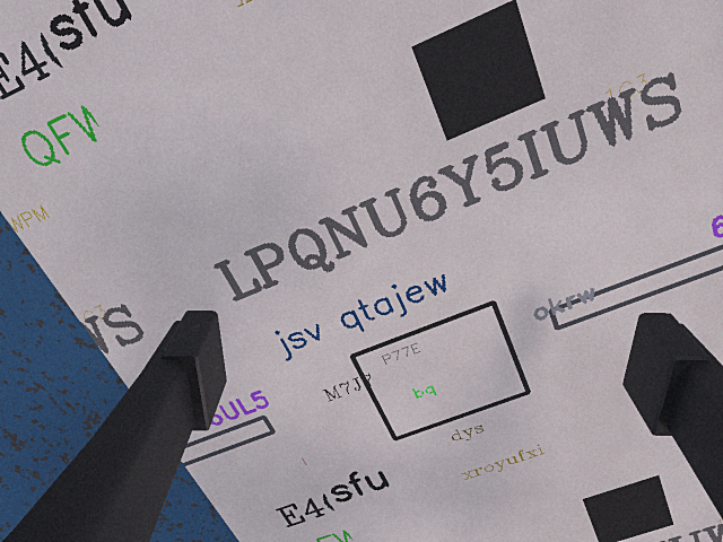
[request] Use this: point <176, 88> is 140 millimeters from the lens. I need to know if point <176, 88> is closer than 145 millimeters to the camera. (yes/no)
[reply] Yes.
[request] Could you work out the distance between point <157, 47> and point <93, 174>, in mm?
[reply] Straight line: 36 millimeters.
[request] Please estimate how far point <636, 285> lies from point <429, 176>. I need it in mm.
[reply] I get 66 millimeters.
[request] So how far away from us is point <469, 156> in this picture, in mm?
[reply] 147 millimeters.
